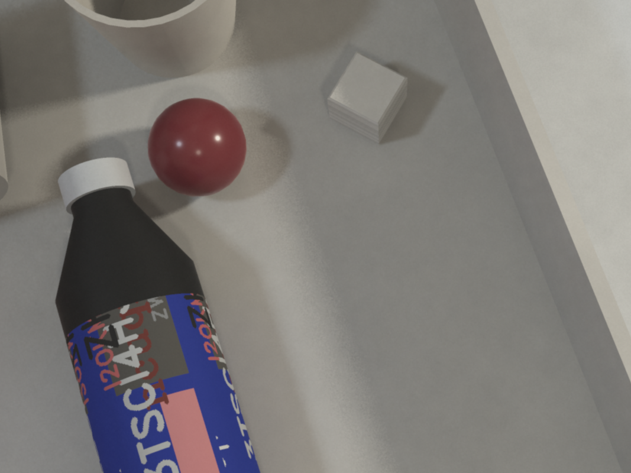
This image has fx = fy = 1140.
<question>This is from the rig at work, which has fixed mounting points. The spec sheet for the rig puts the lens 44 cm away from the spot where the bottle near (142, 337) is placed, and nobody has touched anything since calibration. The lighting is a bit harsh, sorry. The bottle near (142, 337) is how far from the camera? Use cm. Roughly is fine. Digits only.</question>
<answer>44</answer>
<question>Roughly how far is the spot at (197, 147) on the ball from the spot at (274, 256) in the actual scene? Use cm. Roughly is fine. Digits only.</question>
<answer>6</answer>
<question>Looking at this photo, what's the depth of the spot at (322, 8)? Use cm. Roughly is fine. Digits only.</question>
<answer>54</answer>
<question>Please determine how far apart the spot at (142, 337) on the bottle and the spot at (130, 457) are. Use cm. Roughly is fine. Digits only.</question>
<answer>5</answer>
